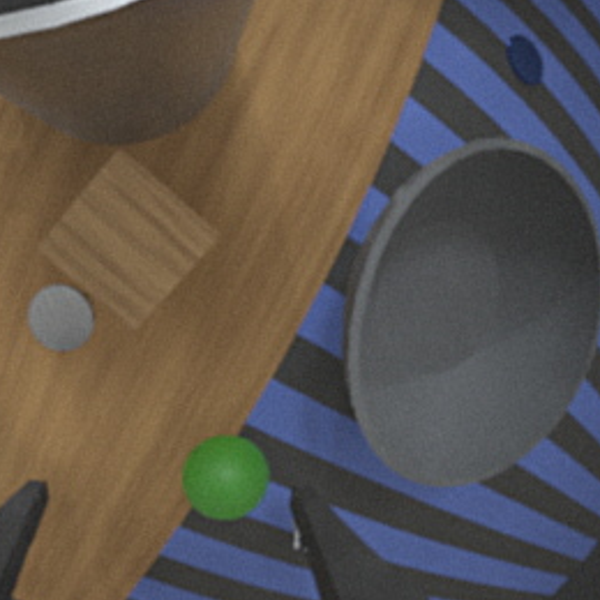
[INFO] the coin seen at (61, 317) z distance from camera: 12.6cm
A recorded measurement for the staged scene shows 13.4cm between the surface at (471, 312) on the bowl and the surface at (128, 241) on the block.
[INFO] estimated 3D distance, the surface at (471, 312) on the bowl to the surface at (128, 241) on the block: 13.4cm
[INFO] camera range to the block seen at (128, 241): 9.9cm
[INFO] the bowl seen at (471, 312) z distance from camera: 16.8cm
